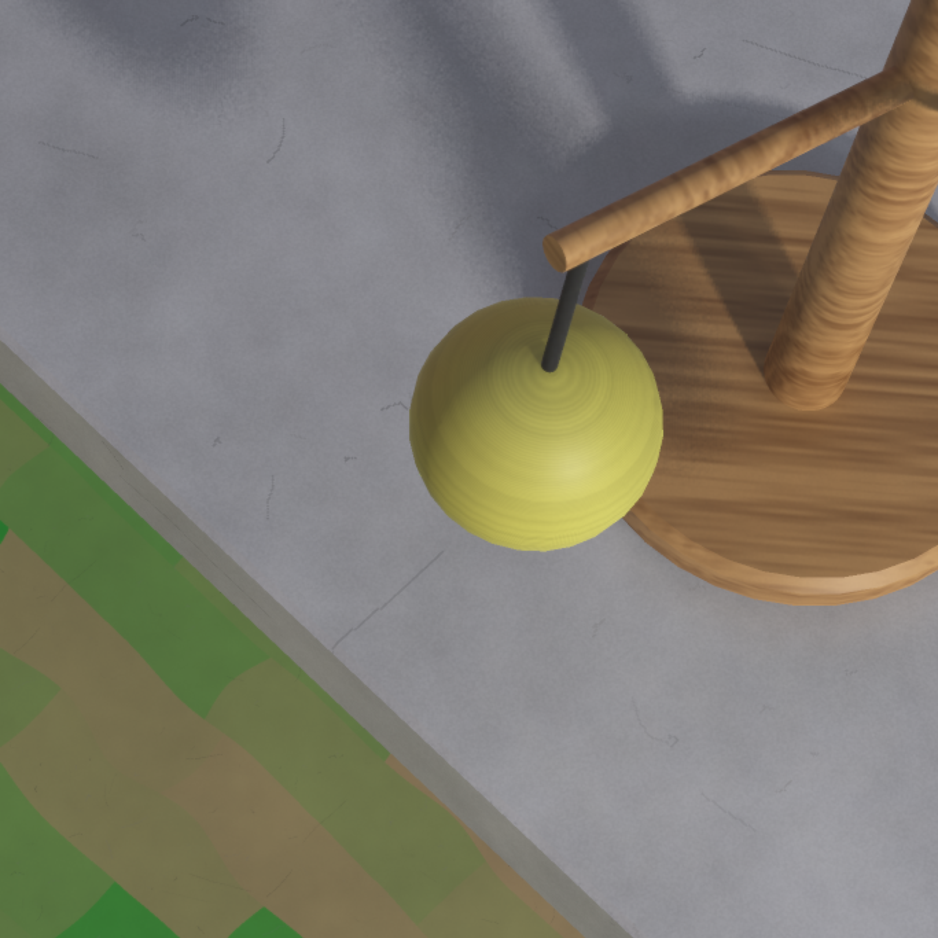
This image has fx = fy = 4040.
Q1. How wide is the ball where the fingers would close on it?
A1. around 5.6 centimetres

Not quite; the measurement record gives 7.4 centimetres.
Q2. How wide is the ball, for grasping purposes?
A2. 7.4 centimetres

